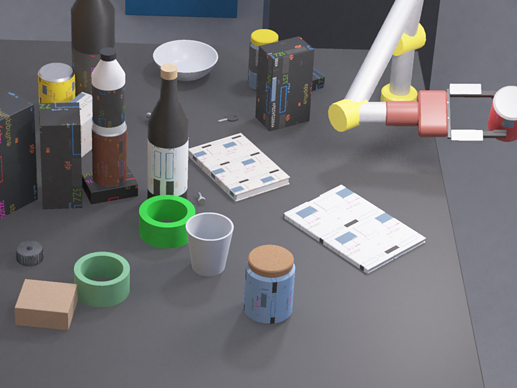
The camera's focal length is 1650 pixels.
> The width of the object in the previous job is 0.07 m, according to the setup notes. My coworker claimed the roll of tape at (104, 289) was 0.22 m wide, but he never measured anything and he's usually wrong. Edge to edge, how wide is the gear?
about 0.05 m
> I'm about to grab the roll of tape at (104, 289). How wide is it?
about 0.1 m
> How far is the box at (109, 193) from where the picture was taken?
about 3.15 m
